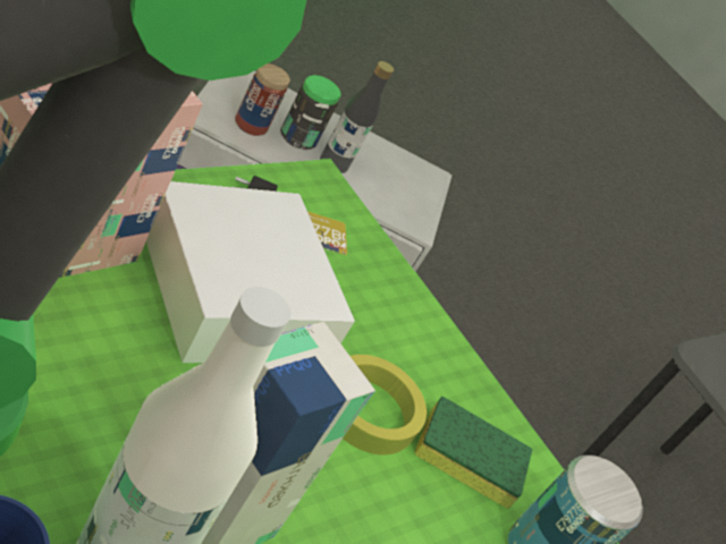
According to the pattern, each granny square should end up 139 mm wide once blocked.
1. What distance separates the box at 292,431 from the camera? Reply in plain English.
The z-distance from the camera to the box at 292,431 is 701 mm.
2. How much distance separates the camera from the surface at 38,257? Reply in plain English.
The surface at 38,257 sits 666 mm from the camera.
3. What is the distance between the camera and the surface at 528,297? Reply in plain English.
The distance between the lens and the surface at 528,297 is 2813 mm.
